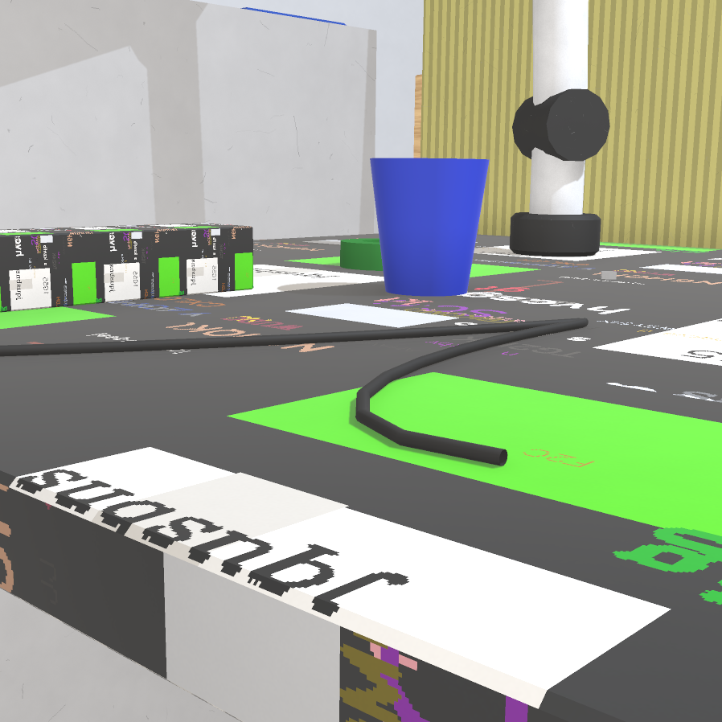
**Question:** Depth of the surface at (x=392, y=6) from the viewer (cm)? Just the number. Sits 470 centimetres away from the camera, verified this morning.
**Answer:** 470

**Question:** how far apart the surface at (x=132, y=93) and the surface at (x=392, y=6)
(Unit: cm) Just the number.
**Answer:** 366

